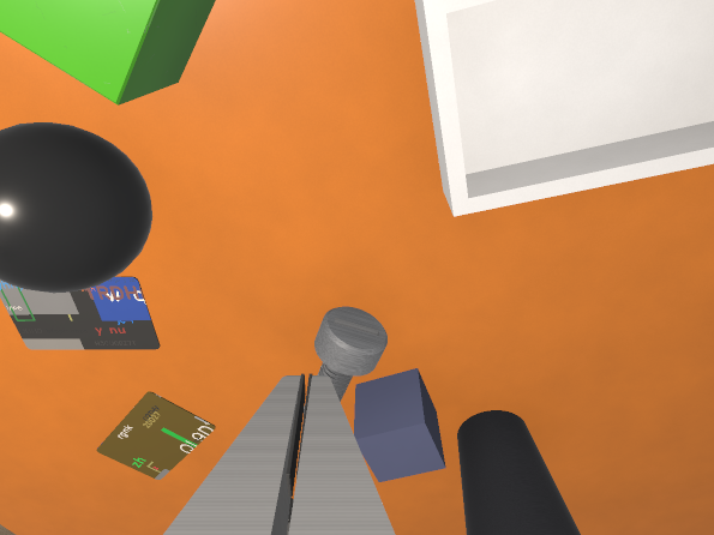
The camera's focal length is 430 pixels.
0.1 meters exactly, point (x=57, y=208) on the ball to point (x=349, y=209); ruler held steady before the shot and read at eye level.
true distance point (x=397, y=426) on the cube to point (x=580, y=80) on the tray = 0.16 meters
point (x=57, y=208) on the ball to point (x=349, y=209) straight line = 0.1 meters
